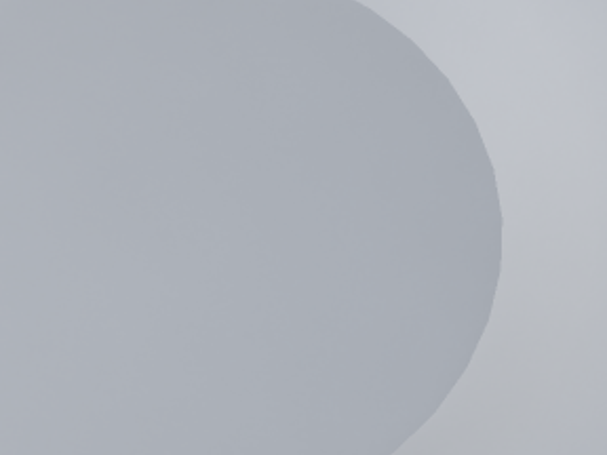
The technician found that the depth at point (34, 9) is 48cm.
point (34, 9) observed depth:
48cm
